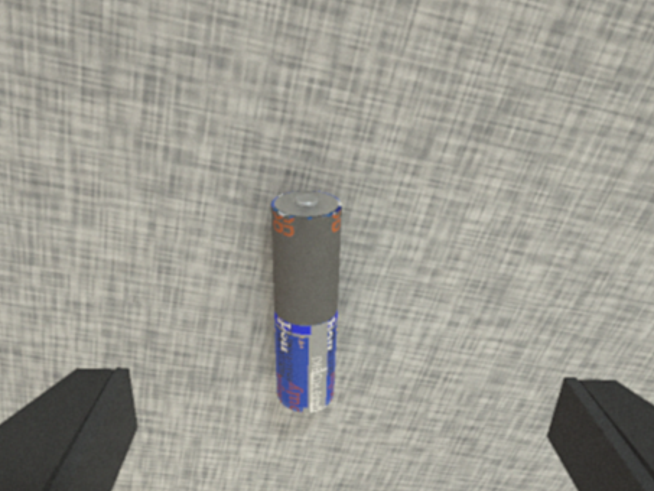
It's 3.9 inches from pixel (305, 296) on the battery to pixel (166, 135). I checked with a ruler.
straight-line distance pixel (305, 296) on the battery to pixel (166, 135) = 3.9 inches
